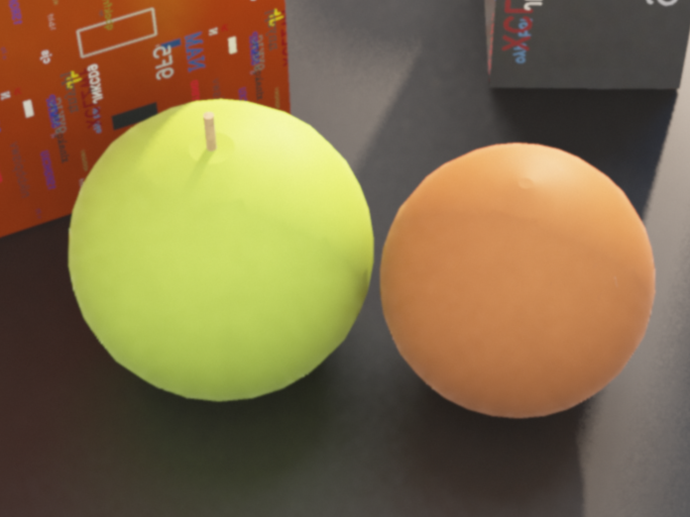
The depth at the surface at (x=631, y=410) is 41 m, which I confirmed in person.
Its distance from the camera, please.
41 m can't be right. It looks like about 40.8cm.

